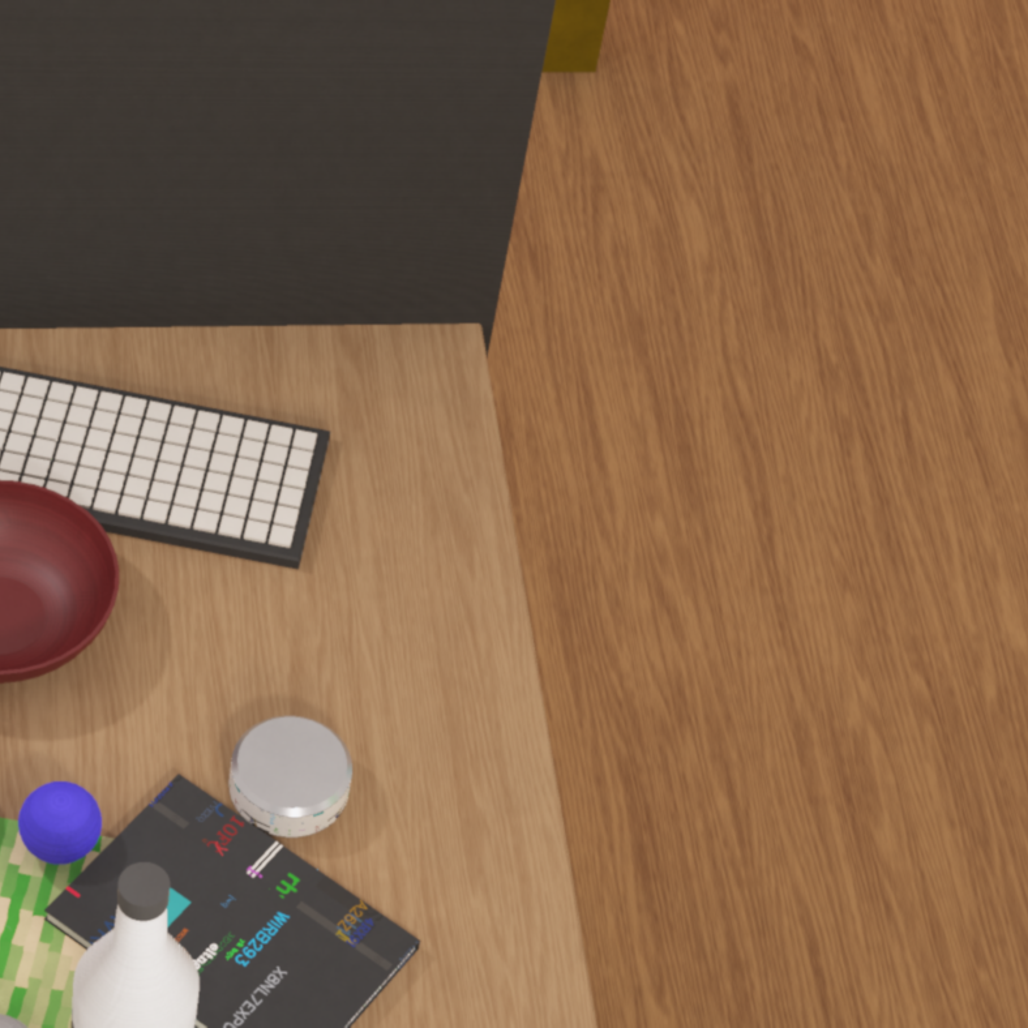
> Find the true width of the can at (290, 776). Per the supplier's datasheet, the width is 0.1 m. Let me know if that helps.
You said it's 0.1 m.
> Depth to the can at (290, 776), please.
It's 2.68 m away.
